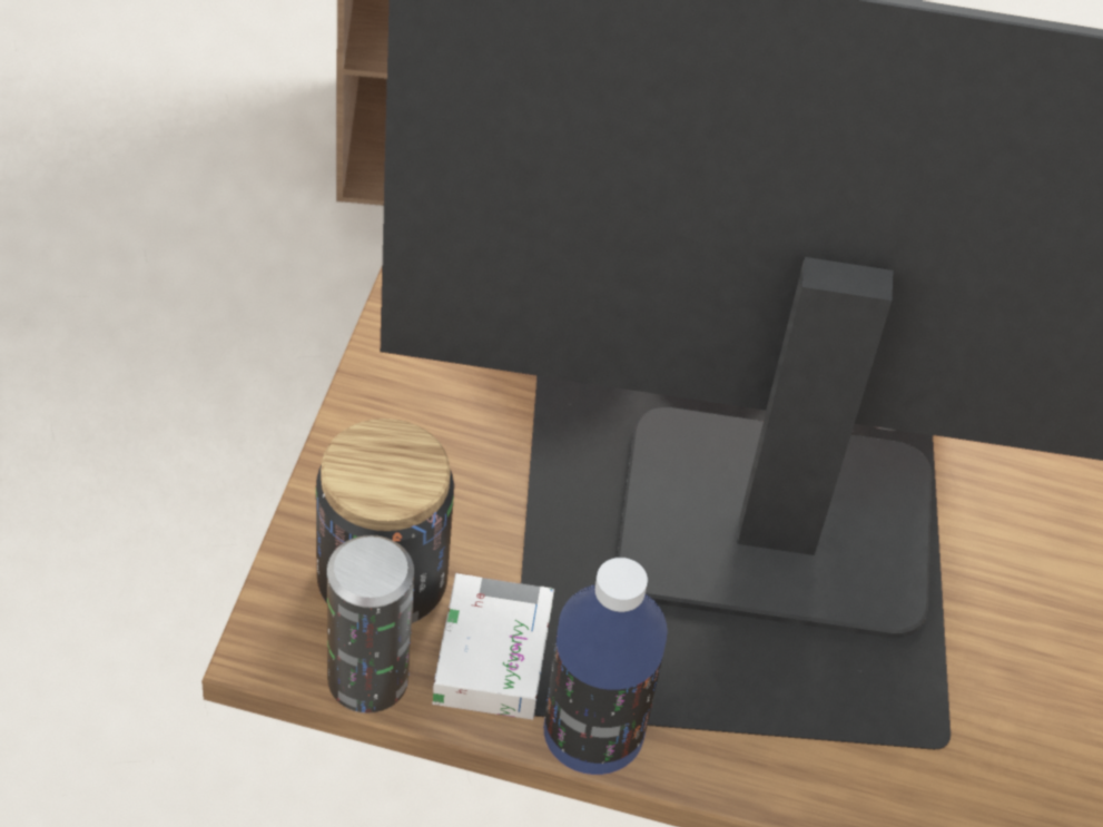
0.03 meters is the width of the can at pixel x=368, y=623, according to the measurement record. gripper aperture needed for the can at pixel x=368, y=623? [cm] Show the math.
True span ≈ 3.0 cm (as stated)
There's nothing to calculate: the width is 3.0 cm.
